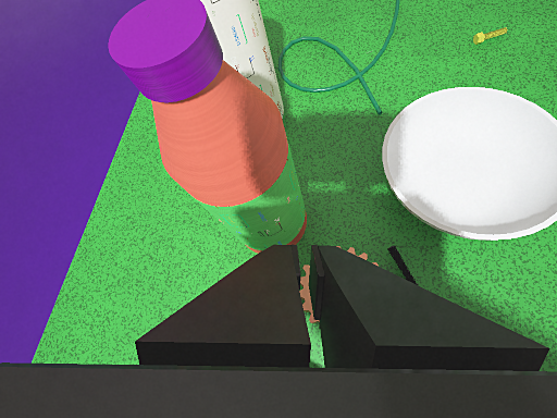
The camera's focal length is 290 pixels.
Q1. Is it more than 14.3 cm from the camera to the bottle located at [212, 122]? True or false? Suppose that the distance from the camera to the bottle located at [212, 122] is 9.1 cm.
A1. False

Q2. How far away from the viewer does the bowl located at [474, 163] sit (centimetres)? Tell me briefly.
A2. 19.7 cm from the camera.

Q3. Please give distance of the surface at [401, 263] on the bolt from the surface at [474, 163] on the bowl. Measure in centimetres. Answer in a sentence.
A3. It comes to 8.8 cm.

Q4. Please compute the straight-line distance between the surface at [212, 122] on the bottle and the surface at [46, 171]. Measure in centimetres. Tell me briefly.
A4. Straight line: 174.9 cm.

